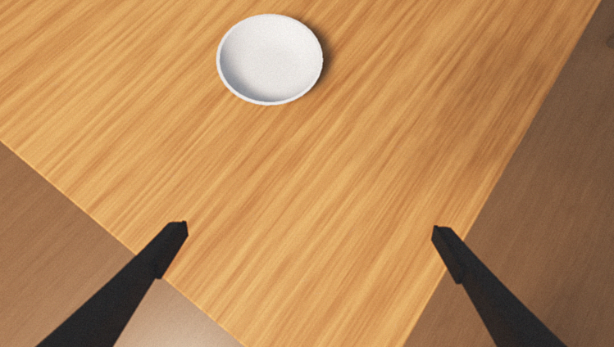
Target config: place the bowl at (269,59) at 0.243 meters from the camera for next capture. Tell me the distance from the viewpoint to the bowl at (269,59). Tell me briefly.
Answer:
The camera is 0.339 meters from the bowl at (269,59).
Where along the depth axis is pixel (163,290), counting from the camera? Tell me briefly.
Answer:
The camera is 0.89 meters from pixel (163,290).
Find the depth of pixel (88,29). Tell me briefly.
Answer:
The camera is 0.348 meters from pixel (88,29).
